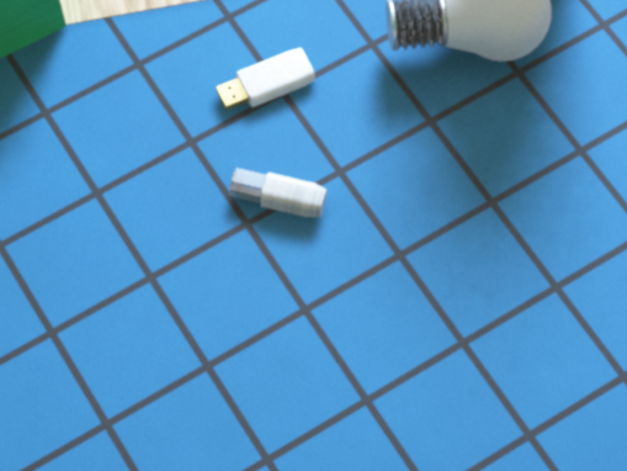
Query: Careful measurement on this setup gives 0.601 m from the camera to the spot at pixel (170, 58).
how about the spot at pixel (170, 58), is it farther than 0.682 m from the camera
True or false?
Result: false
